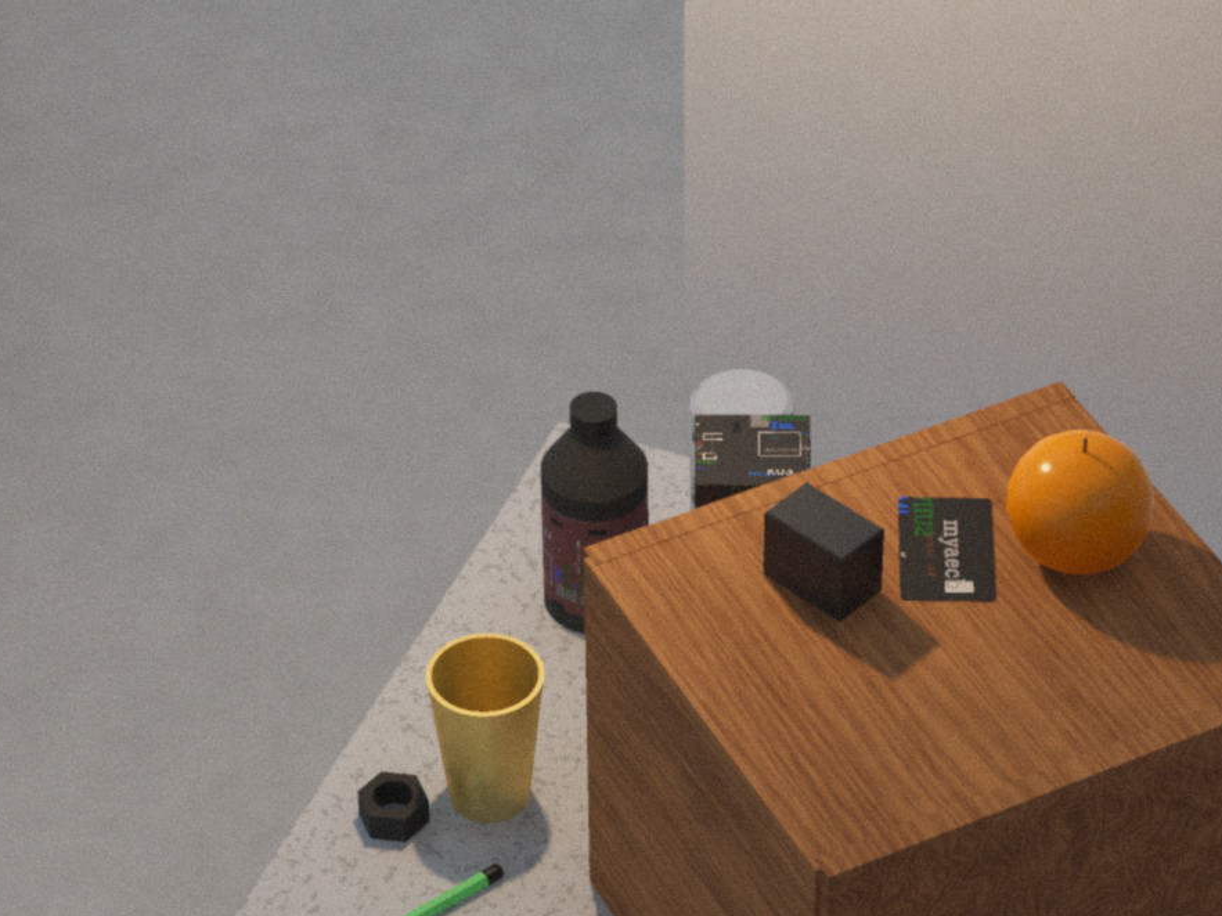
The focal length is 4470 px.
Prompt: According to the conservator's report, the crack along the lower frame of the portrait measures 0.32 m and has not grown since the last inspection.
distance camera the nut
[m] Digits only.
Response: 2.72

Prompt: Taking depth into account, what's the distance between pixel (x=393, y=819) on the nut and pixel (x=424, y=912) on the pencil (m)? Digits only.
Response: 0.07

